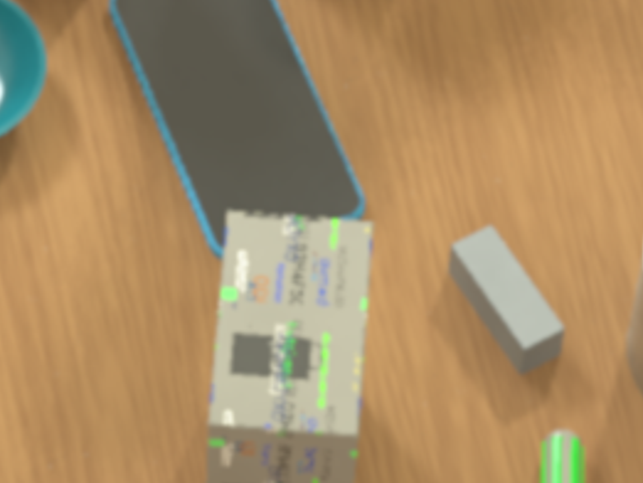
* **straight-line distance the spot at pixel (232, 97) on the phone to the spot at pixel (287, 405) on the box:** 0.27 metres
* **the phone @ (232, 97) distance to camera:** 2.1 metres
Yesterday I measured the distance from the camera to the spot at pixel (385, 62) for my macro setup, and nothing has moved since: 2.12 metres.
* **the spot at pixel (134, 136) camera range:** 2.1 metres
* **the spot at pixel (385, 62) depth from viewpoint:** 2.12 metres
